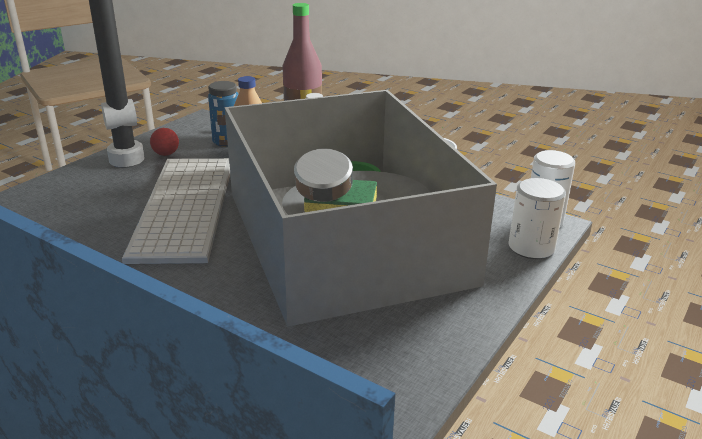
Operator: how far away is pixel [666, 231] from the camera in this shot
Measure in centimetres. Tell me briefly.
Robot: Depth: 271.8 cm.
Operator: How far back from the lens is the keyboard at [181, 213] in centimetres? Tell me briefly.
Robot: It's 116.1 cm away.
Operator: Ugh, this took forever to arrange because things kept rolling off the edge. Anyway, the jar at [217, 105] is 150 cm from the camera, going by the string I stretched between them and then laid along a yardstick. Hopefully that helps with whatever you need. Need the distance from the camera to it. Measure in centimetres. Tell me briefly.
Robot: It's 150 cm away.
